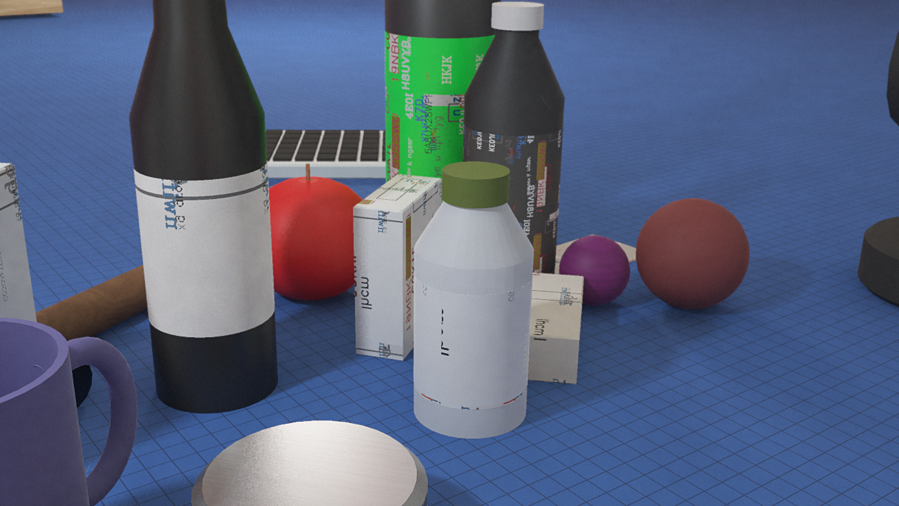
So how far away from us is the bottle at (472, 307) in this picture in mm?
419 mm

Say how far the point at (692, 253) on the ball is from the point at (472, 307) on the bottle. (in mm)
184 mm

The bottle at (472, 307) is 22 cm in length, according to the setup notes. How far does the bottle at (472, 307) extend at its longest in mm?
220 mm

